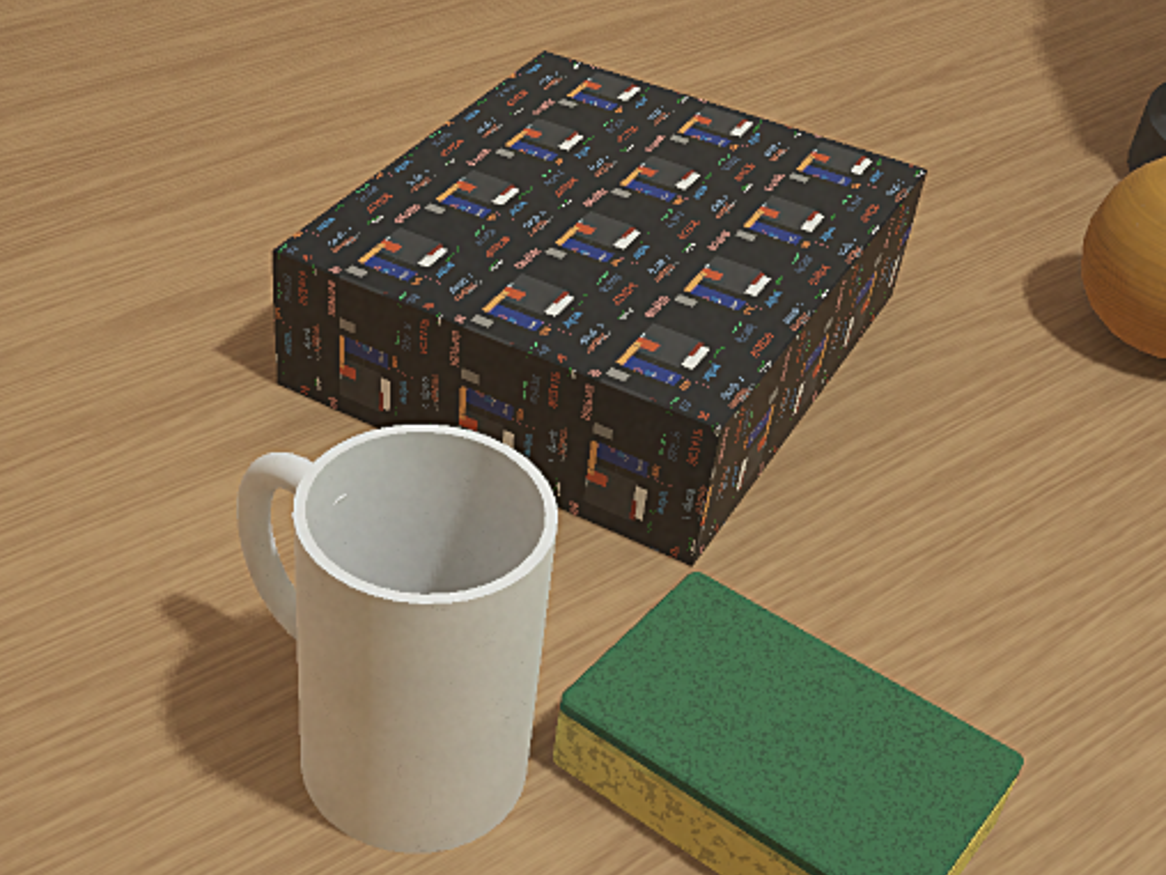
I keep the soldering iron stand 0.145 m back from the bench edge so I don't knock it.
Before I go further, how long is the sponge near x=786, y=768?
0.109 m

